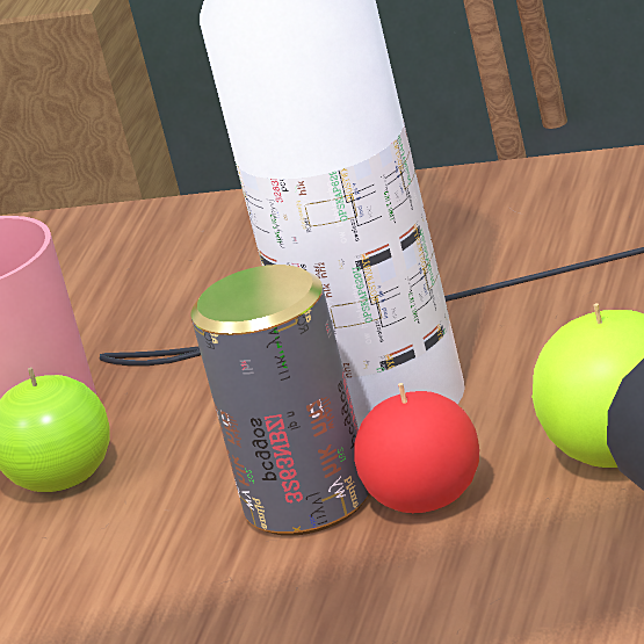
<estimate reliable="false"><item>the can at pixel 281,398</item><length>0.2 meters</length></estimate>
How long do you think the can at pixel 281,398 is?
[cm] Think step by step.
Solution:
Distance from the camera ≈ 167.2 cm
Edge pixels: (248, 270), (314, 532)
Apparent size = √((314 - 248)² + (532 - 270)²) = 270 px
Focal length ≈ 3380 px
Real size = distance from the camera × apparent size / focal length = 167.2 × 270 / 3380 = 13.4 cm
